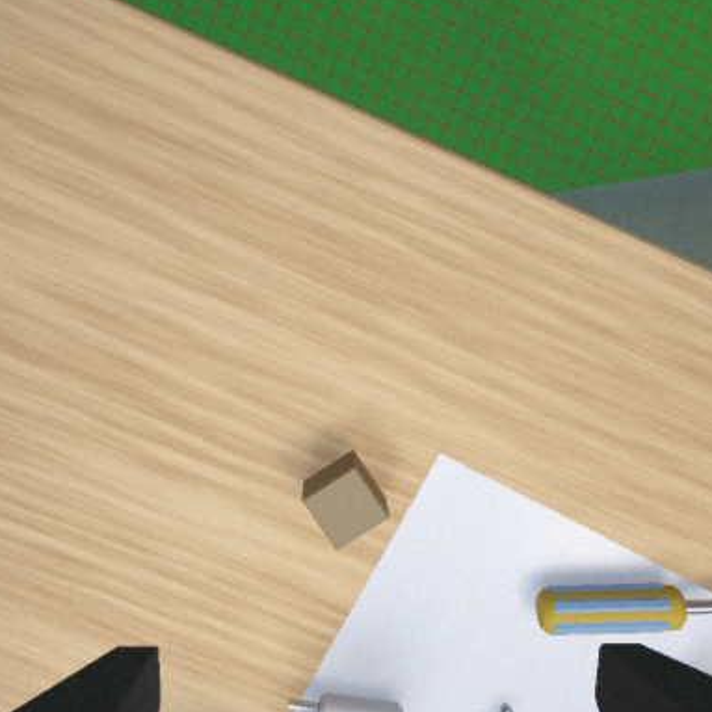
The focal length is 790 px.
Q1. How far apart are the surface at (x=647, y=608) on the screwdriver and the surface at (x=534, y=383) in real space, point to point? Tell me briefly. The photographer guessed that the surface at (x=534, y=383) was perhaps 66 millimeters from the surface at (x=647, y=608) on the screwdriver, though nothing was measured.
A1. approx 127 millimeters

